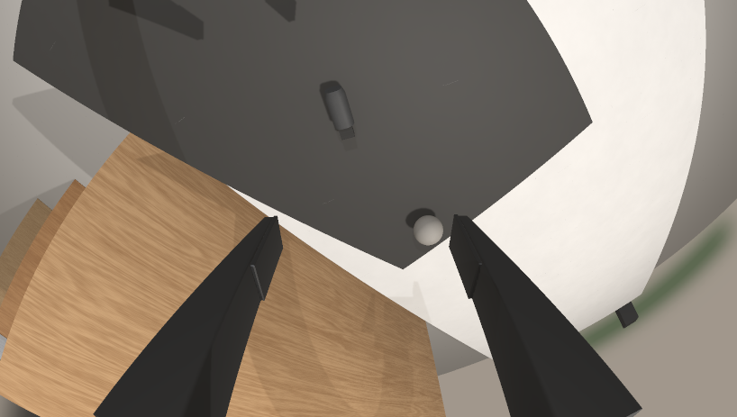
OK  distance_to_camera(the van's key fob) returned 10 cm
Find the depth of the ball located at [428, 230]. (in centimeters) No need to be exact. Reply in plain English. Around 38 cm.
